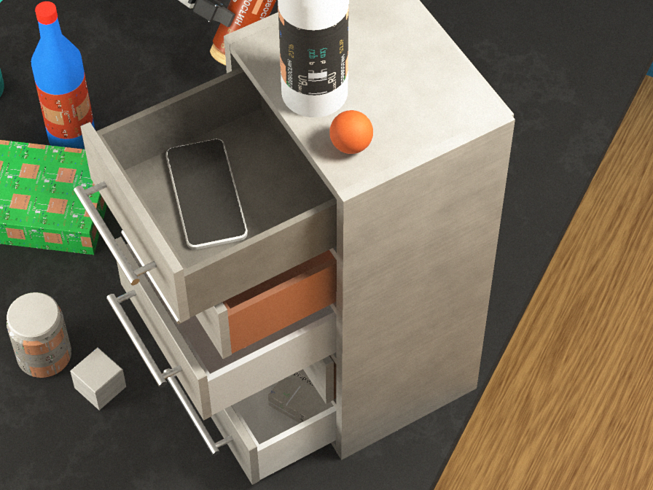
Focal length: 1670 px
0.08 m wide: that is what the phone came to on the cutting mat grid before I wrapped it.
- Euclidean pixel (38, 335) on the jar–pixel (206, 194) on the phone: 0.53 m.
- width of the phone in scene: 0.08 m.
